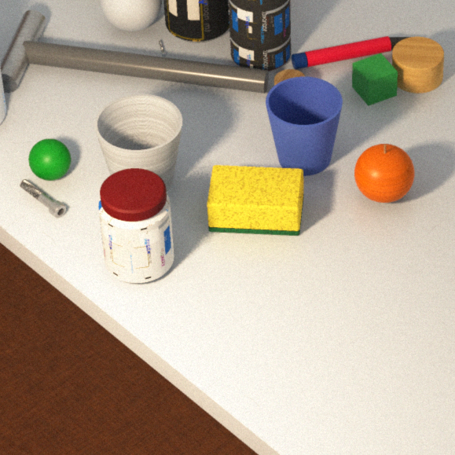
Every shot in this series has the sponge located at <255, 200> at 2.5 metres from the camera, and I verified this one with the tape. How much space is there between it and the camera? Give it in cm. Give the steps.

Distance from the camera = 250.0 cm (from the question)
Answer: 250.0 cm
